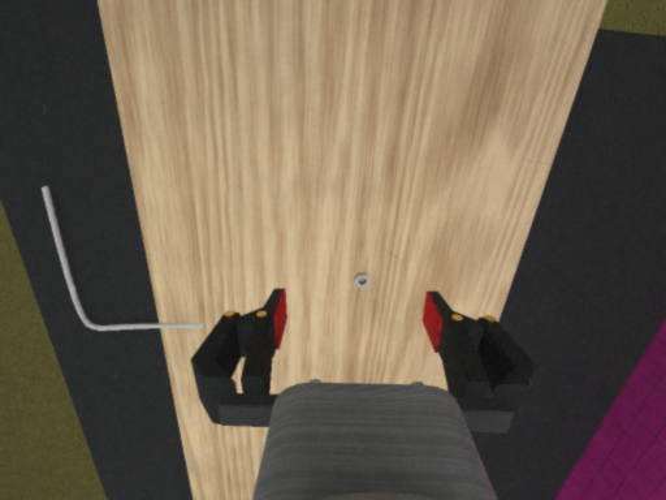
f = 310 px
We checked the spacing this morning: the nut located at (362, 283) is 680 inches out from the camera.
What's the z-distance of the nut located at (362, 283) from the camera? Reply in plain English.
About 11.8 inches, going by the photo. Is 680 inches a typo?
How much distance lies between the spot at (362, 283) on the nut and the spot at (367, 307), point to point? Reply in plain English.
Roughly 1.3 inches.
